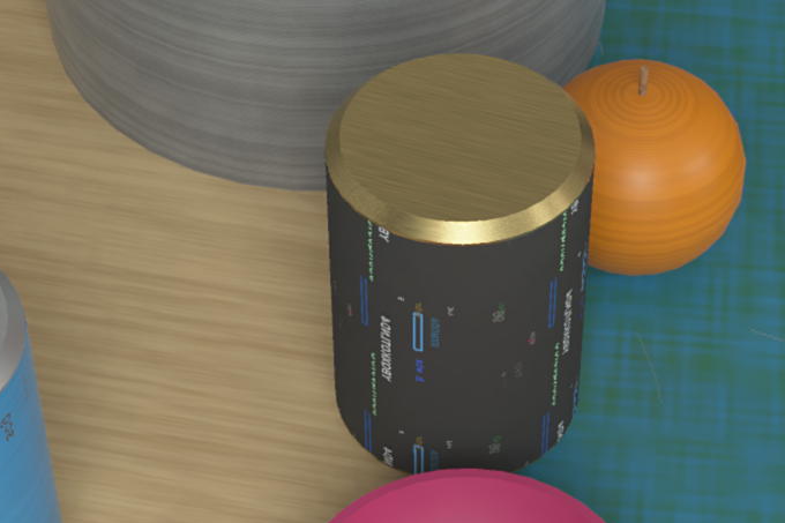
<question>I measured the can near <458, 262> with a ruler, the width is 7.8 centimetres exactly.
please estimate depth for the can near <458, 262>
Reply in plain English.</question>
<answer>The can near <458, 262> has a depth from the camera of 74.9 centimetres.</answer>
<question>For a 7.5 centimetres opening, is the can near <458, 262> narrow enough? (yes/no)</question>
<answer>no</answer>
